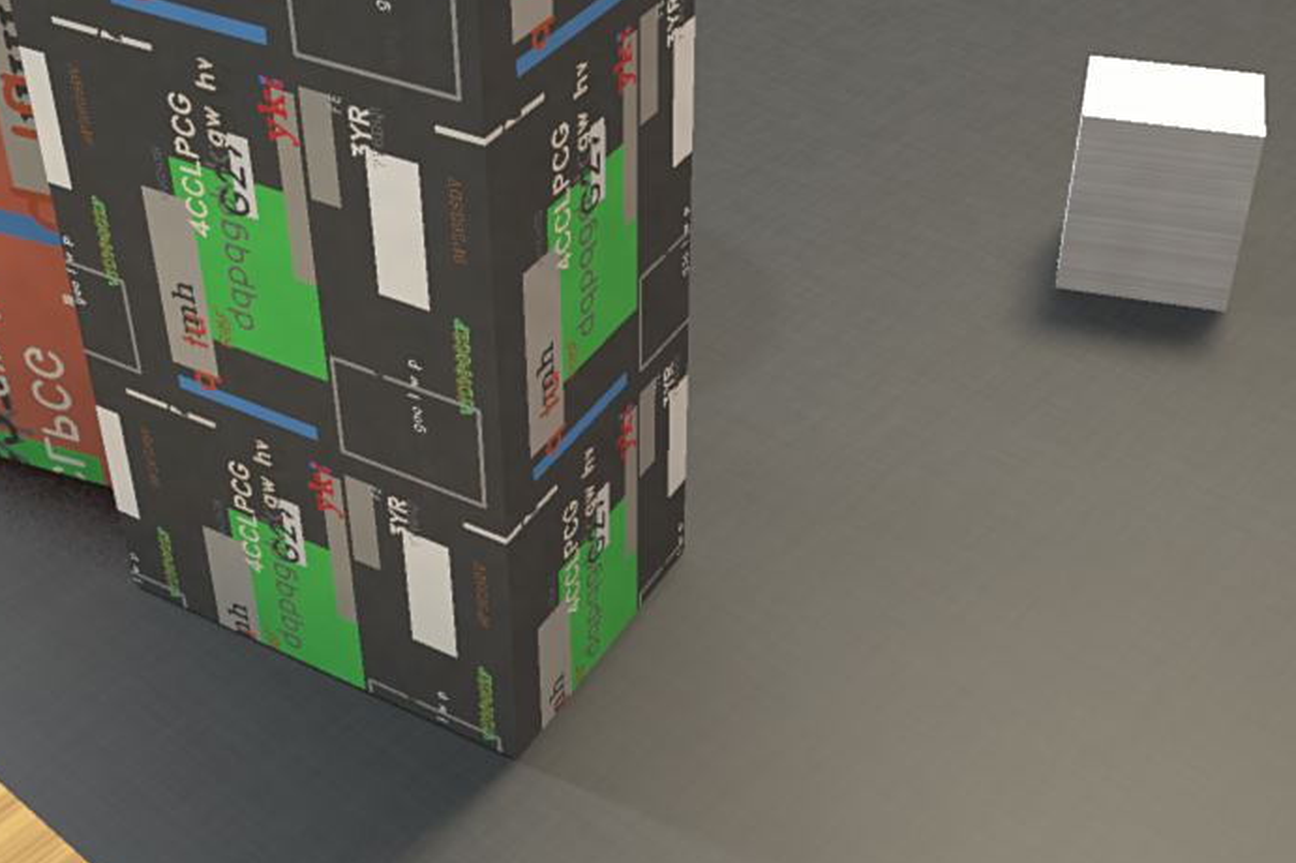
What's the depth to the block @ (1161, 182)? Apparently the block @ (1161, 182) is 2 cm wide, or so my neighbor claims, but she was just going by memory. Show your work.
Real size ≈ 4.1 cm
Endpoints: (1074, 169), (1250, 194)
Size in pixels = sqrt((1250 - 1074)^2 + (194 - 169)^2) = 178 px
Focal length ≈ 1790 px
Depth = focal length * real size / size in pixels = 1790 * 4.1 / 178 = 41.2 cm
